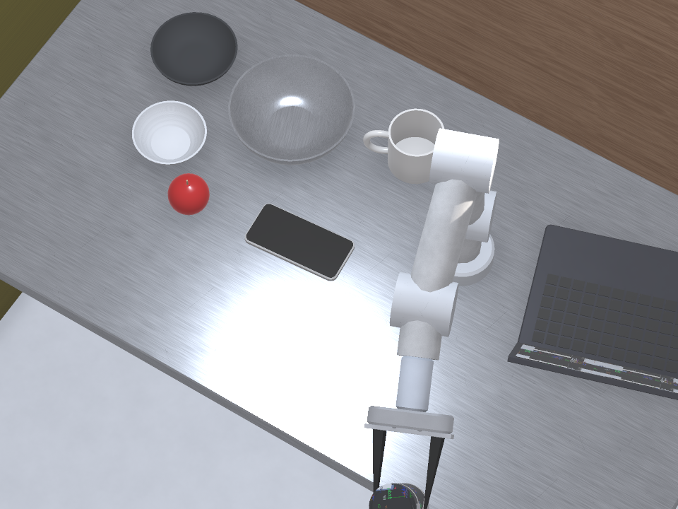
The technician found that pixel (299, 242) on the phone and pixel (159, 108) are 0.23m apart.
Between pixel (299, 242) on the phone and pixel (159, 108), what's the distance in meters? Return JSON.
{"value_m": 0.23}

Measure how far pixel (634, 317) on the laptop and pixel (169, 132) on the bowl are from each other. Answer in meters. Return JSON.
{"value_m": 0.56}

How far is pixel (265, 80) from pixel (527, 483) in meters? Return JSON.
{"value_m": 0.56}

